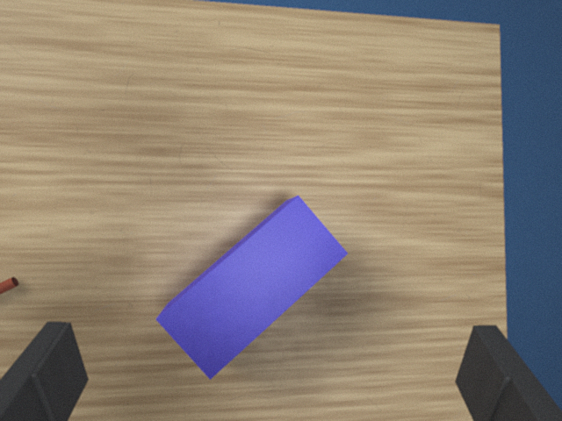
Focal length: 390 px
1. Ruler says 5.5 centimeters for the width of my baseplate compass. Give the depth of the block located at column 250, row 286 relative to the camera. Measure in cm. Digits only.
20.4
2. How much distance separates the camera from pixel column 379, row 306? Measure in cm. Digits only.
25.7
